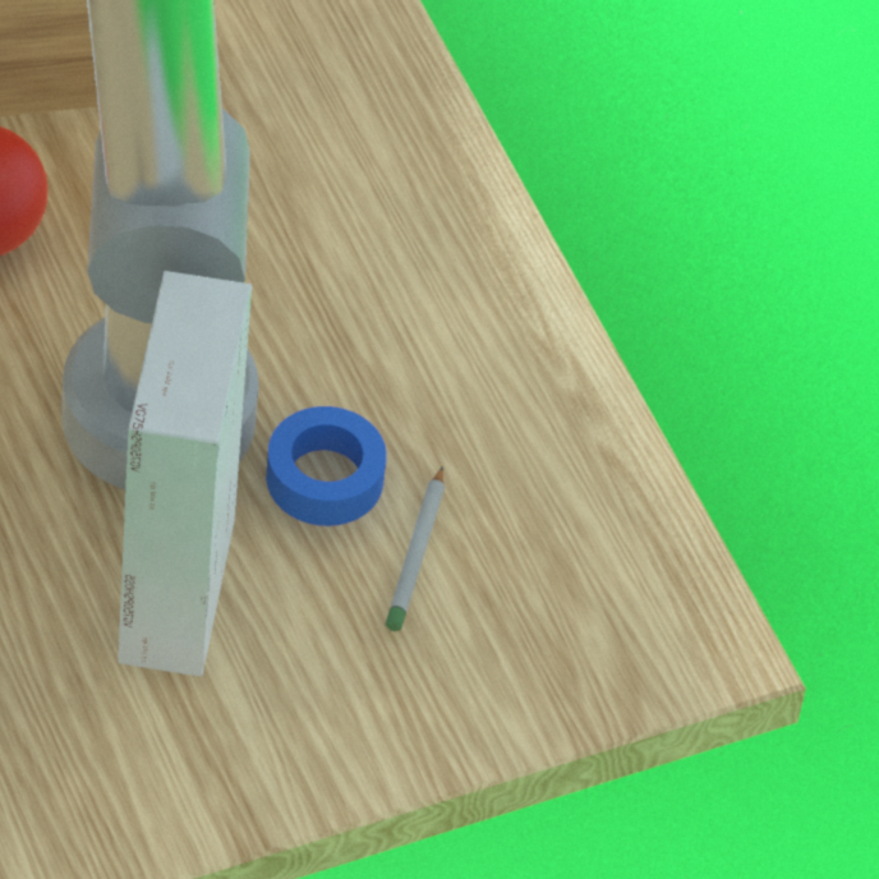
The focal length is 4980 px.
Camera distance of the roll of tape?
roughly 2.2 m

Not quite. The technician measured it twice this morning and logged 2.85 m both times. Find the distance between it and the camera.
2.85 m

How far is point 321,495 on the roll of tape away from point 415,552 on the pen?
roughly 0.06 m

